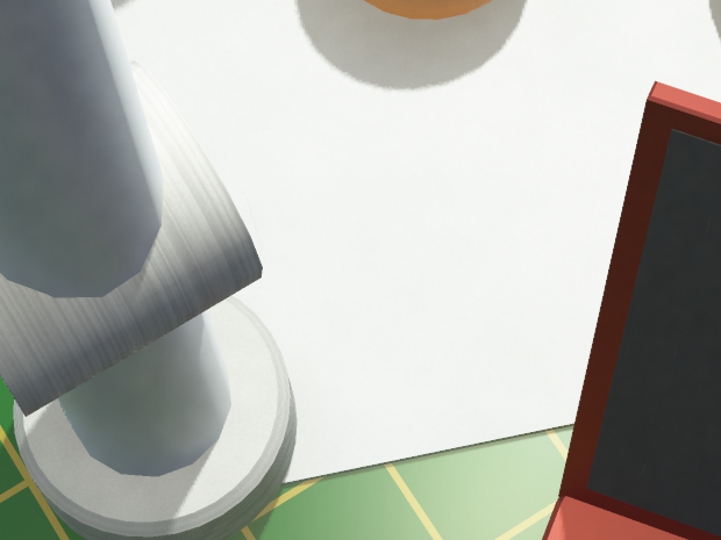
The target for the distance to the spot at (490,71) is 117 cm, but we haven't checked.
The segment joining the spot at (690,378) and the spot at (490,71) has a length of 19 cm.
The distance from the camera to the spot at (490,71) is 90 cm.
